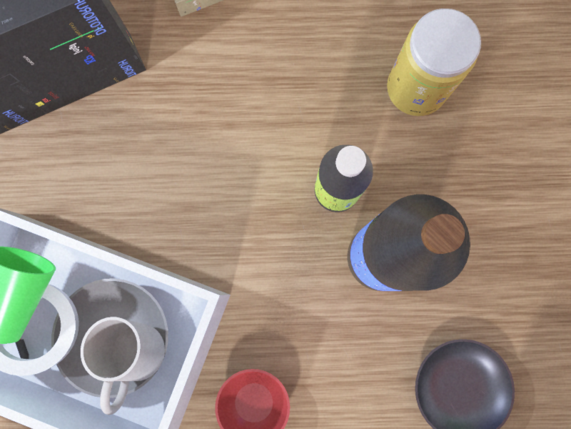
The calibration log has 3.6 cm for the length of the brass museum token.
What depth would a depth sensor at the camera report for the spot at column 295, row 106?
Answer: ~78.1 cm
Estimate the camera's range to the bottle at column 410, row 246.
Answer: ~47.9 cm
